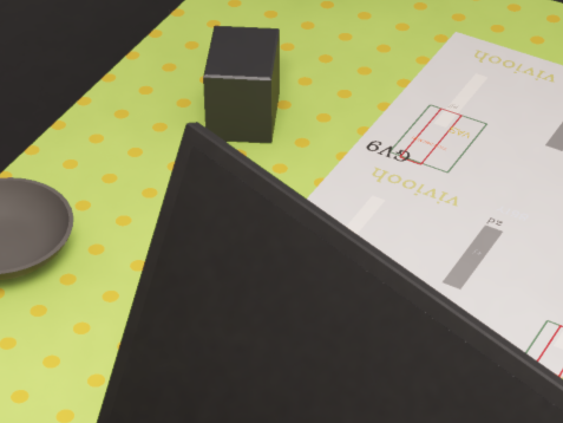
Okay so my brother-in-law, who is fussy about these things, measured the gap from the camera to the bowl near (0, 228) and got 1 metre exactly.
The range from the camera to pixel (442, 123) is 1.086 metres.
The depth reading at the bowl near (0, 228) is 1 metre.
